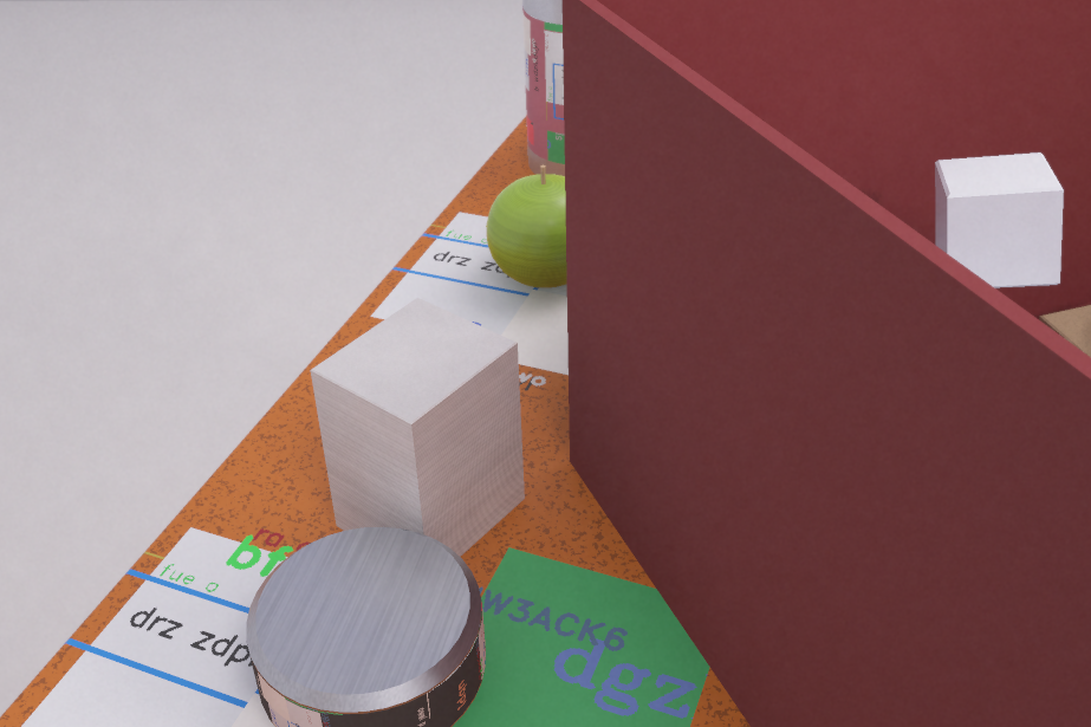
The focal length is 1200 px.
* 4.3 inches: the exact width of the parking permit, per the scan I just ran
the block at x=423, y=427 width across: 3.2 inches
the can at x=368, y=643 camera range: 16.4 inches
